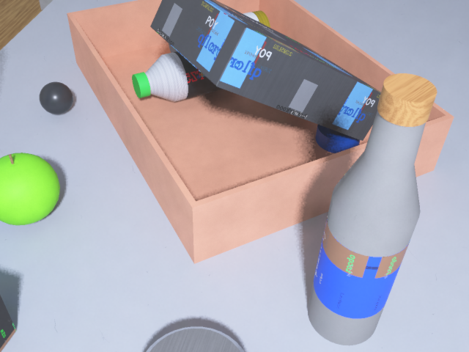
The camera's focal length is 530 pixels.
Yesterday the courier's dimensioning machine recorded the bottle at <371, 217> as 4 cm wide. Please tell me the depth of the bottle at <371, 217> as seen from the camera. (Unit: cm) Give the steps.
Physical size = 4.0 cm (given)
Endpoints: (333, 192), (416, 224)
Size in the image = sqrt((416 - 333)^2 + (224 - 192)^2) = 89 px
Distance from the camera = focal length * physical size / size in the image = 530 * 4.0 / 89 = 23.8 cm
